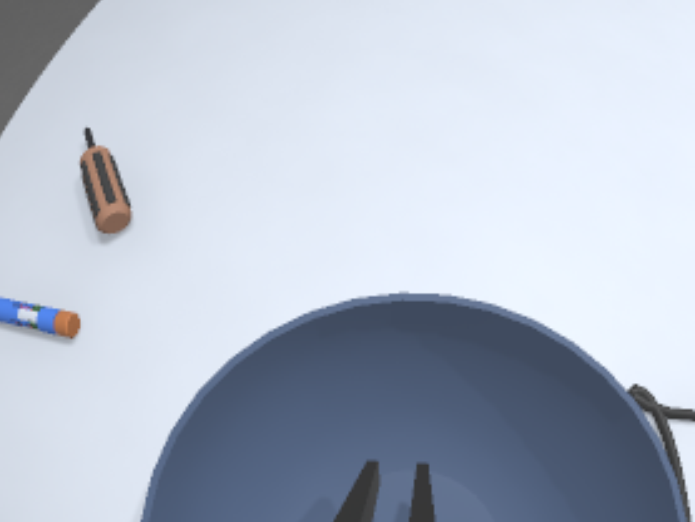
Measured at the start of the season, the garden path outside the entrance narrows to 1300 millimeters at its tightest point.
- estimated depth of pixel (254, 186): 280 millimeters
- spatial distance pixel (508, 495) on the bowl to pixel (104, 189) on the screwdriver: 262 millimeters
